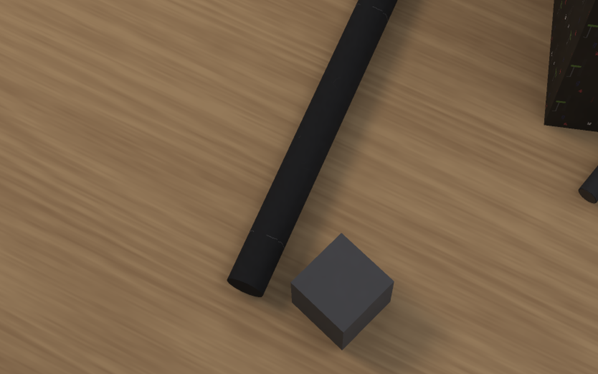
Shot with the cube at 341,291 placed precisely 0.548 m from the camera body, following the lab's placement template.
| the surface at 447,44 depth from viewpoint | 0.627 m. |
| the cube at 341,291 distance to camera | 0.548 m. |
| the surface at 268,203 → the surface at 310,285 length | 0.051 m. |
